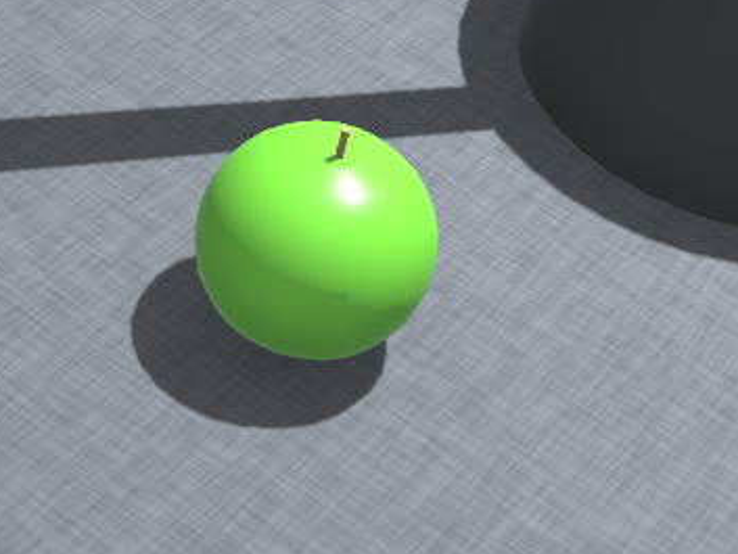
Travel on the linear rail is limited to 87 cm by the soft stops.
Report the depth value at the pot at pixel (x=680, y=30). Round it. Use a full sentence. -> Along the camera's viewing axis, the pot at pixel (x=680, y=30) is 69 cm out.
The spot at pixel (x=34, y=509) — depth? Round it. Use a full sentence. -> The depth at the spot at pixel (x=34, y=509) is 57 cm.
